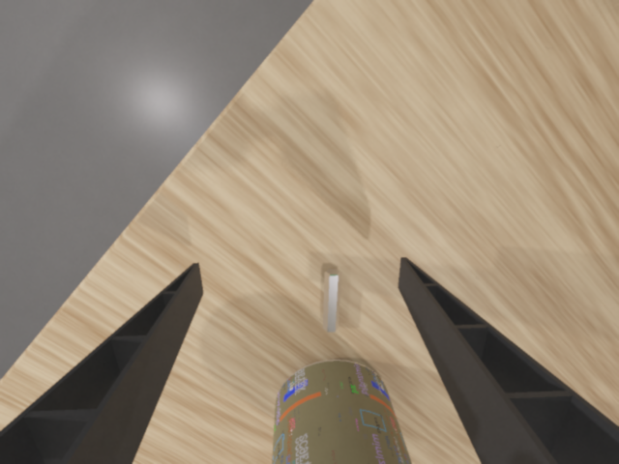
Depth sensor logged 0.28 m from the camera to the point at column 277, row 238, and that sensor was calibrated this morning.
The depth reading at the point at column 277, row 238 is 0.28 m.
